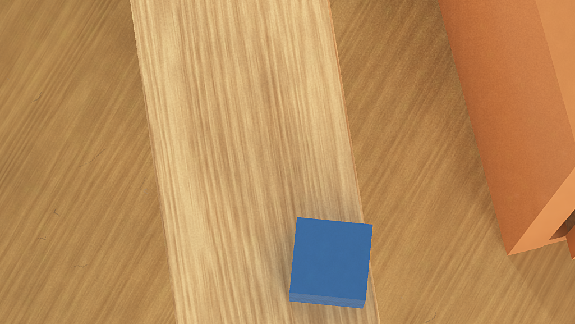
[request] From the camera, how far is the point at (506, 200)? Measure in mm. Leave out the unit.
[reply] 1082
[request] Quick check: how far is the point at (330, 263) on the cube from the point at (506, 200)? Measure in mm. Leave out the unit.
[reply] 203
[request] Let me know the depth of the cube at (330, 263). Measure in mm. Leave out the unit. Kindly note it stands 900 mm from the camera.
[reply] 900
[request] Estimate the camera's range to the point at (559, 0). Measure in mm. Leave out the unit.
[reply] 874
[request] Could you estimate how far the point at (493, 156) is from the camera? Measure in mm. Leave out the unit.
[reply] 1092
